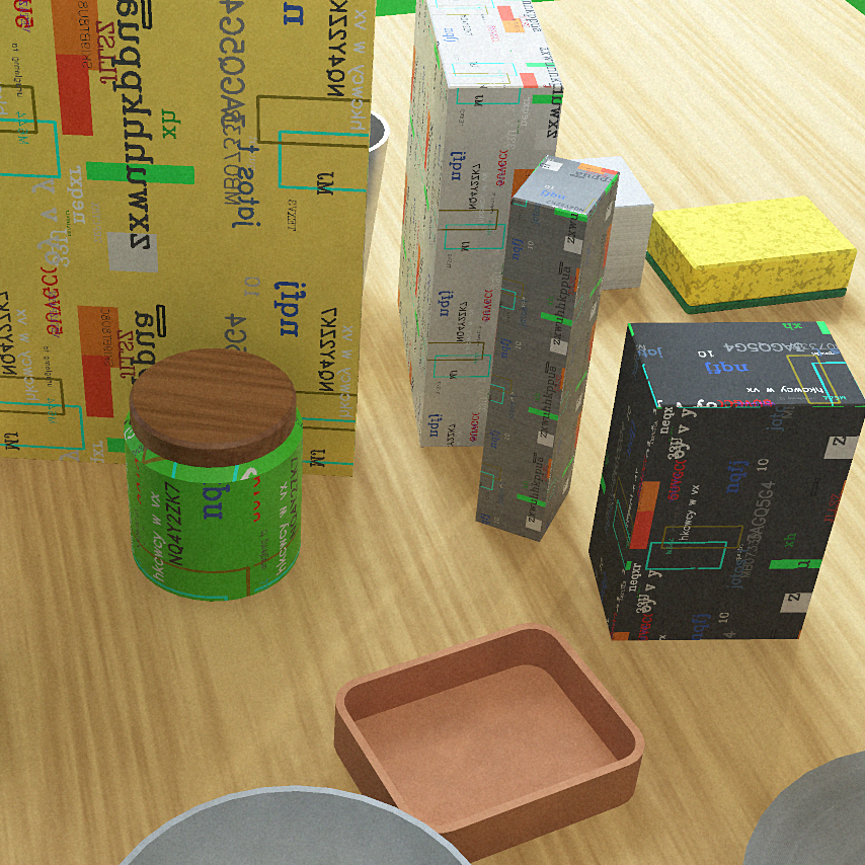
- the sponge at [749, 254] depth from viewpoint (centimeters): 100.8
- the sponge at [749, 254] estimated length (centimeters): 12.8
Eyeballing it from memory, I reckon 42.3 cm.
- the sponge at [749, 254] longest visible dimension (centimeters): 12.8
